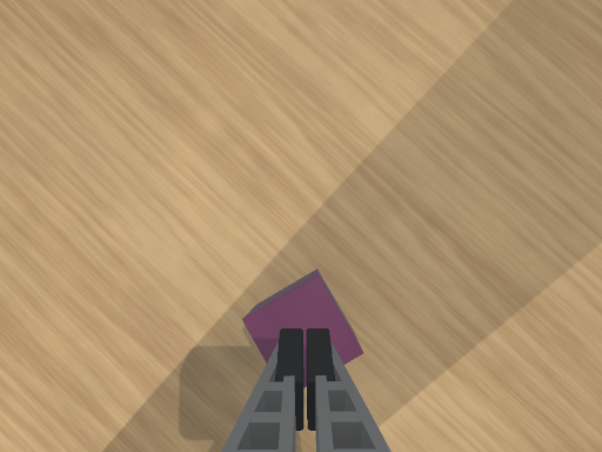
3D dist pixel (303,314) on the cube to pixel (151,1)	0.224 metres
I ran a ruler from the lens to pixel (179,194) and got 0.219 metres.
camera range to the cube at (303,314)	0.169 metres
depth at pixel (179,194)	0.219 metres
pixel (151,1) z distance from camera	0.227 metres
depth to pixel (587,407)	0.203 metres
